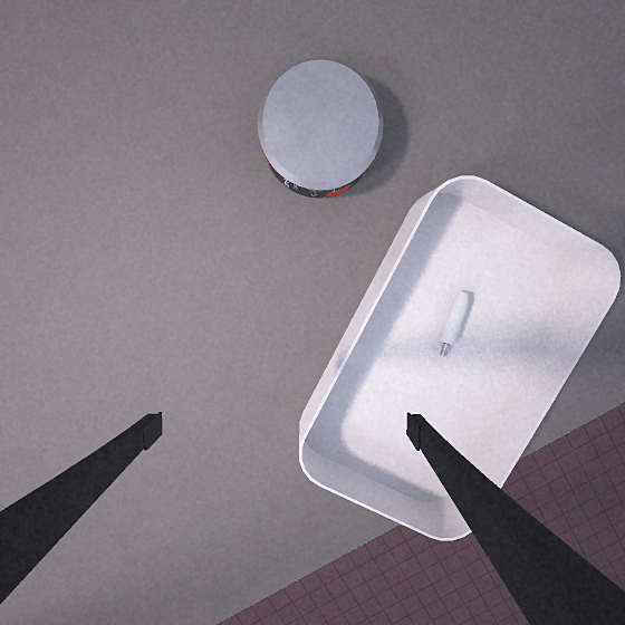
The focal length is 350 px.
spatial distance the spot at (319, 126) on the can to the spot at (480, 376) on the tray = 0.228 m
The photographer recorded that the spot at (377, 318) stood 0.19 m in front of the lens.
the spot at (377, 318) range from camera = 0.19 m
